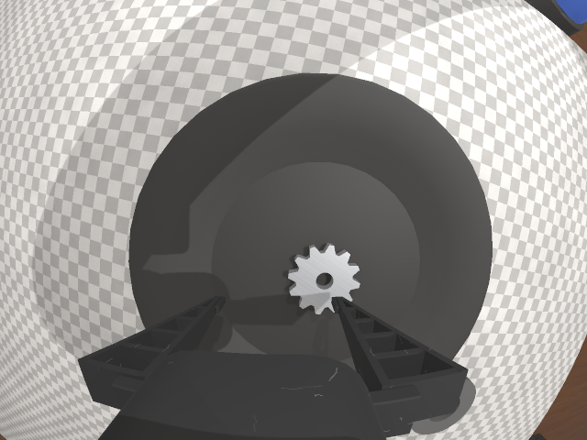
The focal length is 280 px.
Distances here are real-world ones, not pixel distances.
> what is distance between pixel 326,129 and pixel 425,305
About 140 mm
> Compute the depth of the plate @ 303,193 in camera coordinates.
About 174 mm
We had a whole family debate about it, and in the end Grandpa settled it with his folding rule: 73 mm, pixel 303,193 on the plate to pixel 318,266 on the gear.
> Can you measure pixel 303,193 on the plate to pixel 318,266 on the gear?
73 mm
